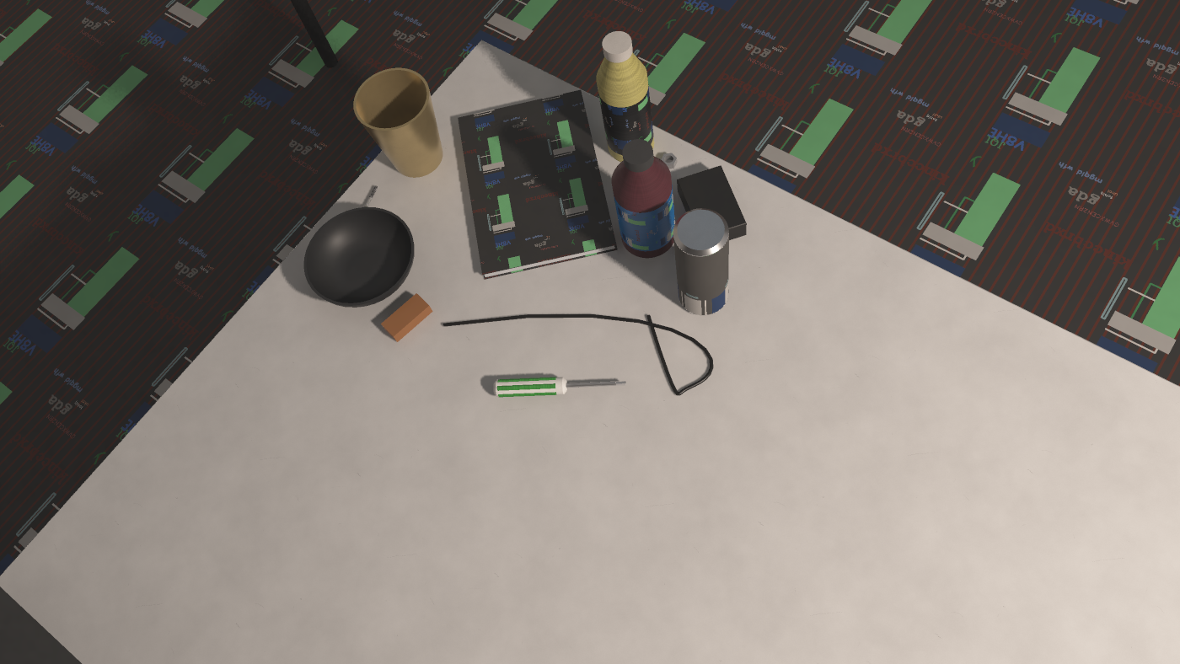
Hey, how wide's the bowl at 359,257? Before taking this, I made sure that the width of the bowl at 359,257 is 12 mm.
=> I think there's been a mix-up: it looks like 12.1 centimetres, not 12 mm.
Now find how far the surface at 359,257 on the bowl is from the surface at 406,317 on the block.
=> It comes to 10.8 centimetres.
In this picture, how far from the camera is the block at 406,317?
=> The block at 406,317 sits about 107.9 centimetres away.
